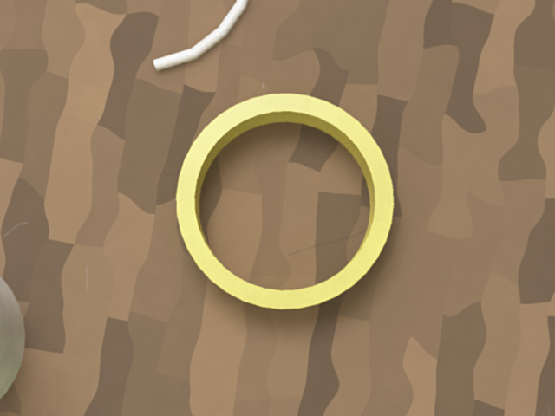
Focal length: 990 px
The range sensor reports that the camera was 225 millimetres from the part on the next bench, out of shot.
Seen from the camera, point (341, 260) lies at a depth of 438 millimetres.
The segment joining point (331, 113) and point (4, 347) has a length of 166 millimetres.
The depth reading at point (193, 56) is 444 millimetres.
